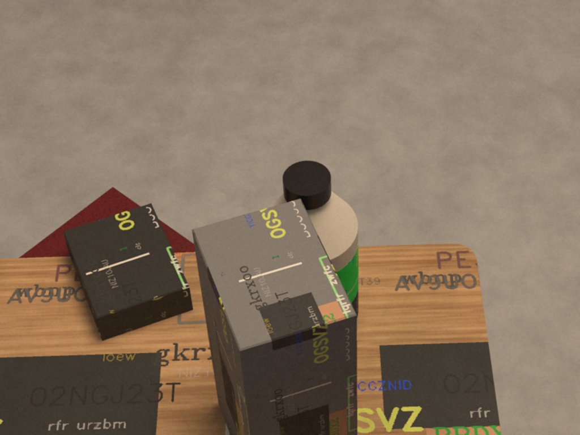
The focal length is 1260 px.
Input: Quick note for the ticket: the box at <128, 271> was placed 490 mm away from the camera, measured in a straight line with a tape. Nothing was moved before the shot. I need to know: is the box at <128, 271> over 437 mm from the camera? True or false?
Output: true
